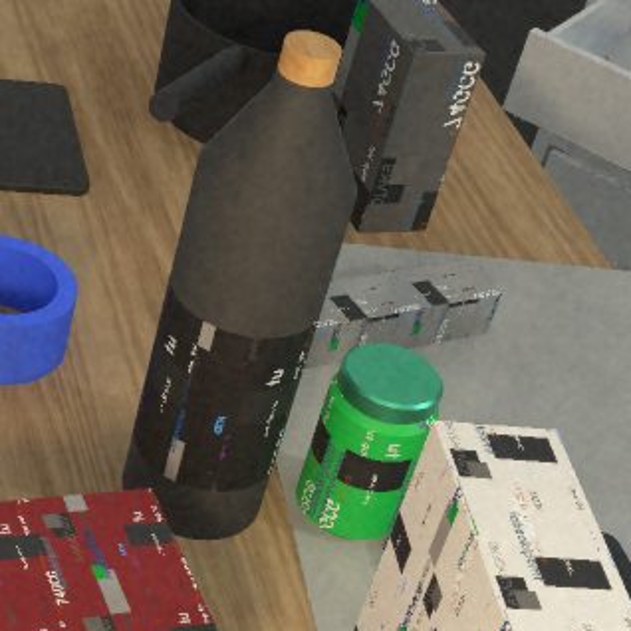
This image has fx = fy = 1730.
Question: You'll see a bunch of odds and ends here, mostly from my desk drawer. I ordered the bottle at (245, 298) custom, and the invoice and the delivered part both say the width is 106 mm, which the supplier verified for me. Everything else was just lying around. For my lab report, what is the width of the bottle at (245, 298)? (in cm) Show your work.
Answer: Physical span = 10.6 cm (given)
No estimate is needed, so the answer is 10.6 cm.
